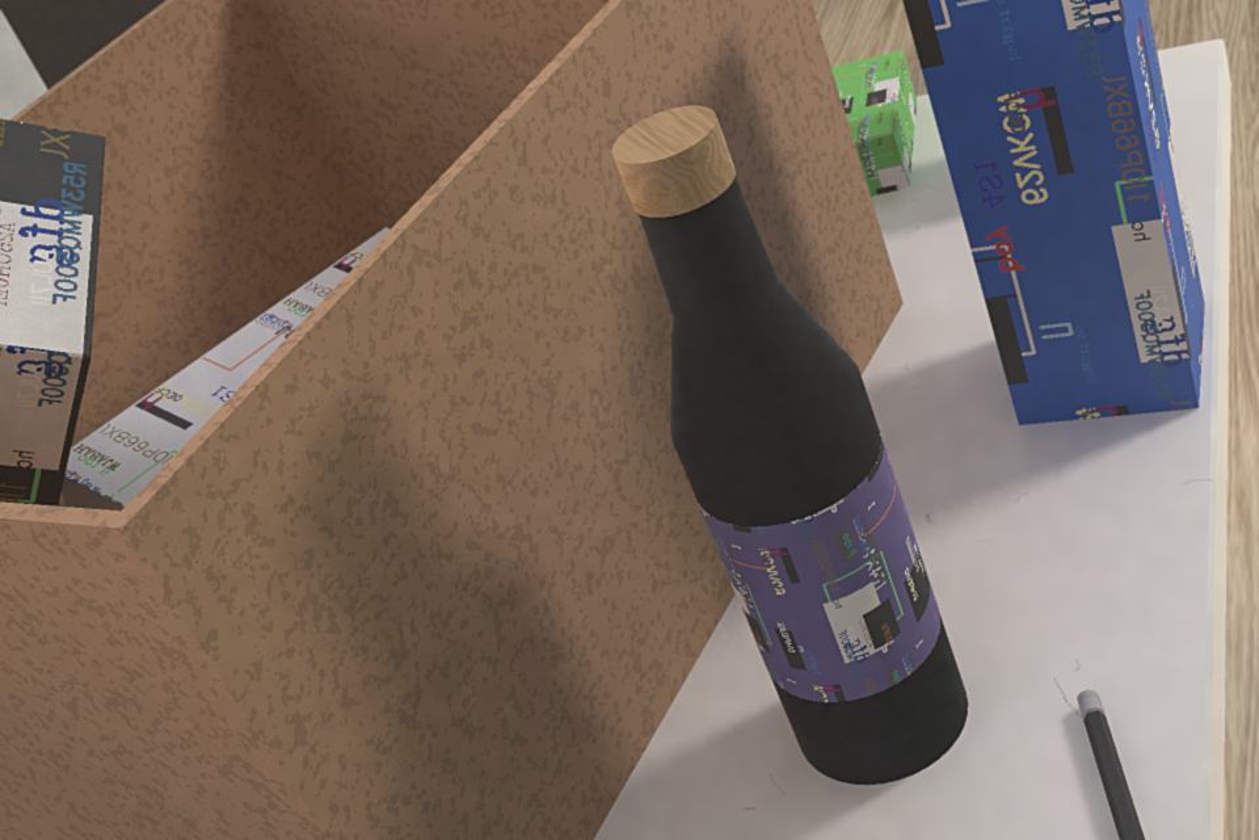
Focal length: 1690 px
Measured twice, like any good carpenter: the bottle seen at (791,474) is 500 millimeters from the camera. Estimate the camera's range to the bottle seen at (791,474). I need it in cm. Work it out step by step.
Distance from the camera ≈ 50.0 cm (given)
There's nothing to calculate: the depth is 50.0 cm.
